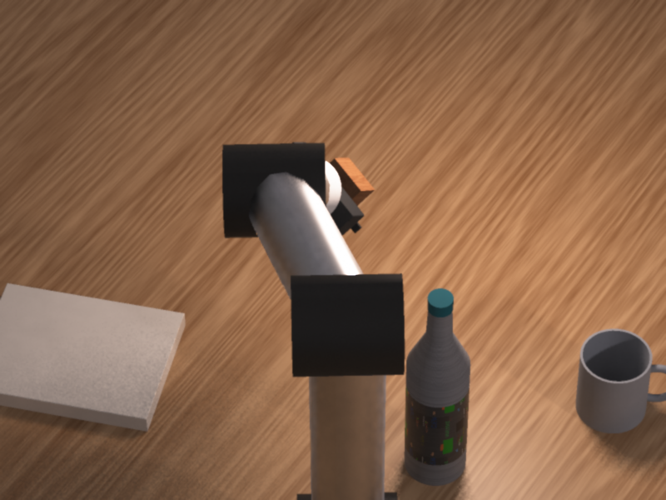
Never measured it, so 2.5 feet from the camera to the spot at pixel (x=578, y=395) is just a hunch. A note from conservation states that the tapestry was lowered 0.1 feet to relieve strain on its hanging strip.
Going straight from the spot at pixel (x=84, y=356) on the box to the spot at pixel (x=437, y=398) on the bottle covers 1.6 feet.
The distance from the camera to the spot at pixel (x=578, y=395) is 10.8 feet.
